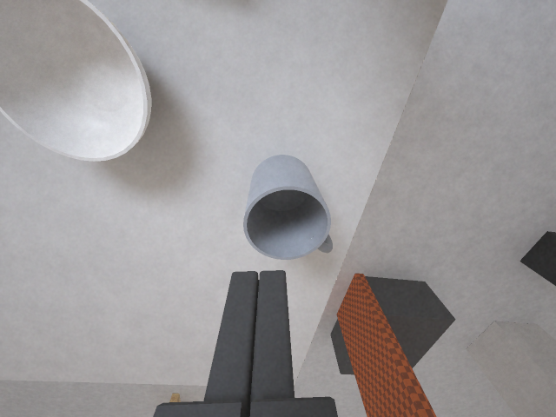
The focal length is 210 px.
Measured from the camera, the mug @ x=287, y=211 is 28 cm away.
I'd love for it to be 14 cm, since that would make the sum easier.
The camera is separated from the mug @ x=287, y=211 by 28 cm.
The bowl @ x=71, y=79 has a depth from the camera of 20.4 cm.
